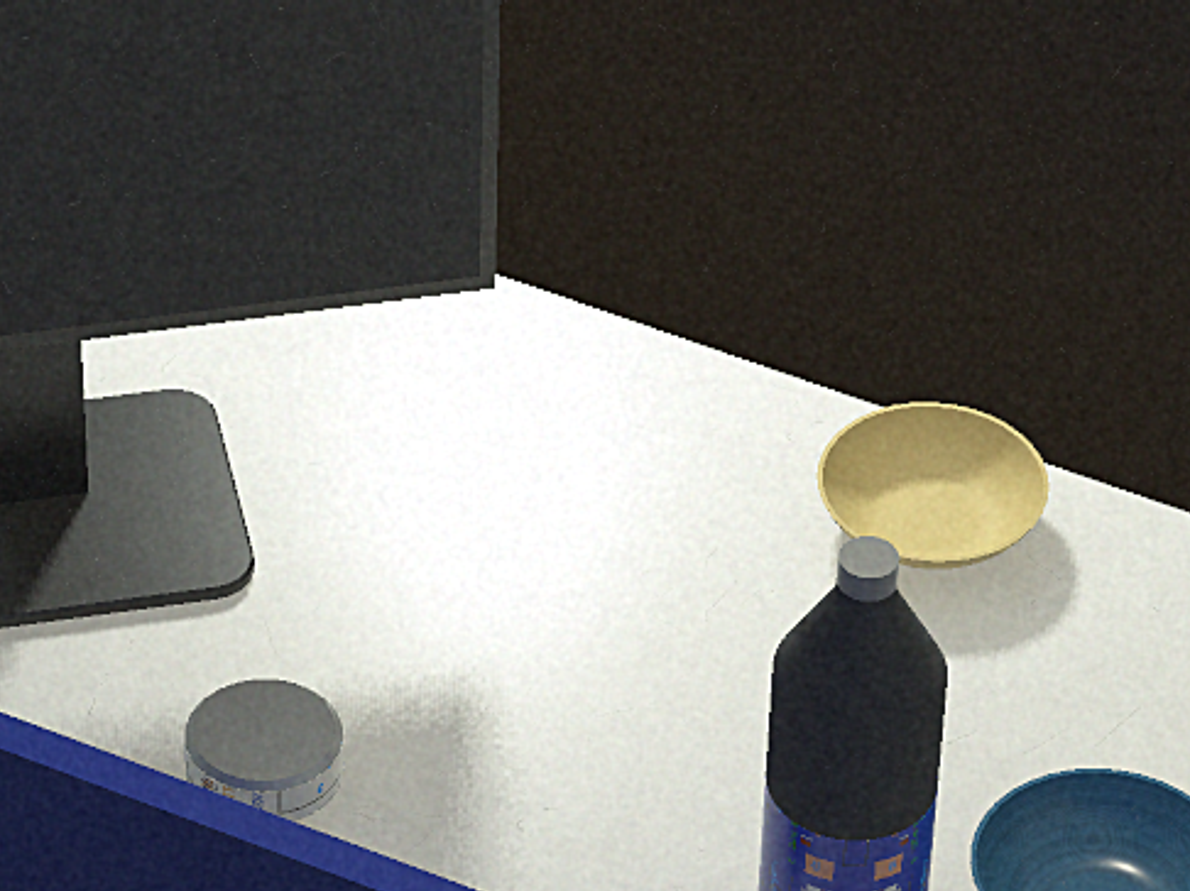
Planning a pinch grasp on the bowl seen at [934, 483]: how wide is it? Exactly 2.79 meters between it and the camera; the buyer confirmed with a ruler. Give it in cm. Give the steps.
Distance = 279.0 cm, as given
Edges: (819, 485), (1046, 485)
Size in pixels = 1046 - 819 = 227 px
Focal length ~ 6150 px
Physical size = distance * size in pixels / focal length = 279.0 * 227 / 6150 = 10.3 cm
